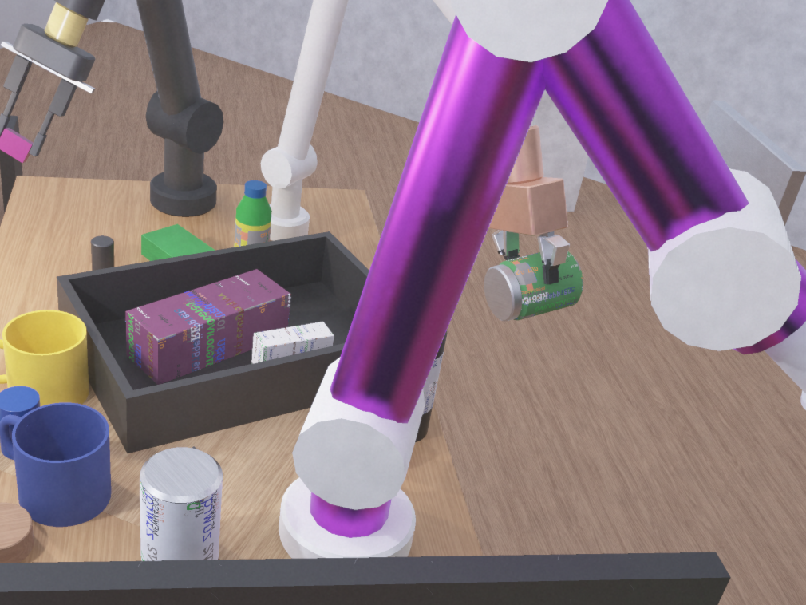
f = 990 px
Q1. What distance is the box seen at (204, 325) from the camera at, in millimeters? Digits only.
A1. 1172

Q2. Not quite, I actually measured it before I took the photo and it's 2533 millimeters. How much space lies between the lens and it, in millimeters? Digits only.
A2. 2533

